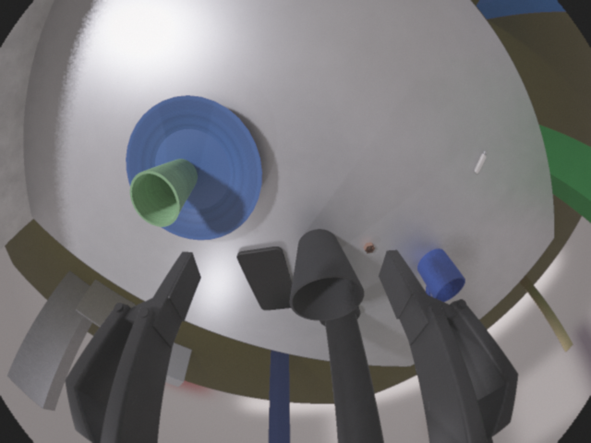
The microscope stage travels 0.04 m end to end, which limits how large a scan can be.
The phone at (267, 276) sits 0.35 m from the camera.
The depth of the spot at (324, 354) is 0.56 m.
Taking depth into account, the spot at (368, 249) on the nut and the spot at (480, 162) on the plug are 0.25 m apart.
